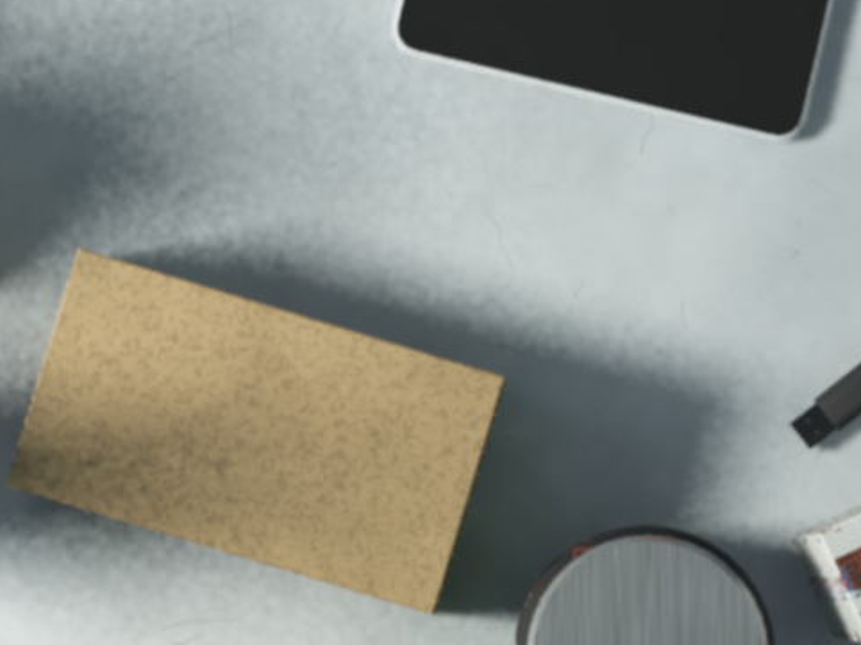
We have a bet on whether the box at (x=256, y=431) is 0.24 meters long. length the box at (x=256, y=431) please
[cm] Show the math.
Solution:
Distance ≈ 186.4 cm
Edge pixels: (41, 366), (470, 496)
Size in pixels = √((470 − 41)² + (496 − 366)²) = 448 px
Focal length ≈ 5410 px
Actual size = distance × size in pixels ÷ focal length = 186.4 × 448 ÷ 5410 = 15.4 cm
